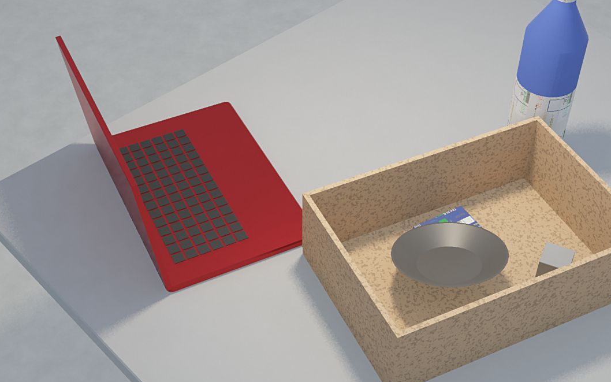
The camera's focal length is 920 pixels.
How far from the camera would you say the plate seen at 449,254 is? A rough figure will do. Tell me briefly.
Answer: I'd estimate 1.3 m.
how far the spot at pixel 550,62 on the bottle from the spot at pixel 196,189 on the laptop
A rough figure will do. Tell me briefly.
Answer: About 0.5 m apart.
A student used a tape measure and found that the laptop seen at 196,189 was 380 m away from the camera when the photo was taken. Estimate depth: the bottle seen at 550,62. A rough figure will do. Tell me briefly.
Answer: About 1.3 m from the camera.
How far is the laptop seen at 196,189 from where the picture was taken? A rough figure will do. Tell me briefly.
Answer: Roughly 1.4 m. The 380 m figure must have the wrong number or unit.
